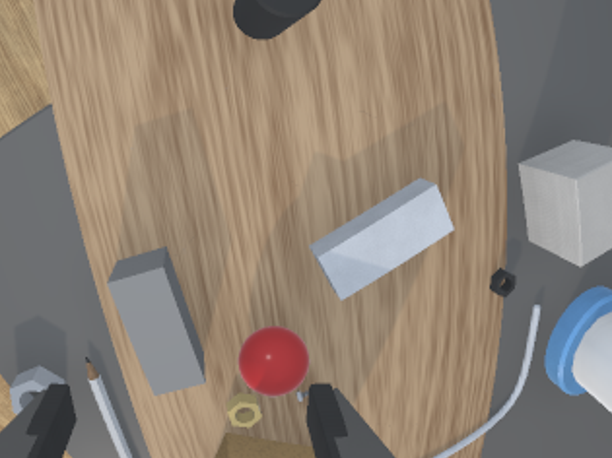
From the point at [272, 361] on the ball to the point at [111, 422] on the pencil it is 4.6 inches.
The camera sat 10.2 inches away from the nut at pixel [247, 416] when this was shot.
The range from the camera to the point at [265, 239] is 9.3 inches.
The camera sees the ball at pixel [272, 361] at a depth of 8.6 inches.
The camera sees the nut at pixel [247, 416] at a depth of 10.2 inches.
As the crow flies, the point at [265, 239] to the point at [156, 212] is 2.2 inches.
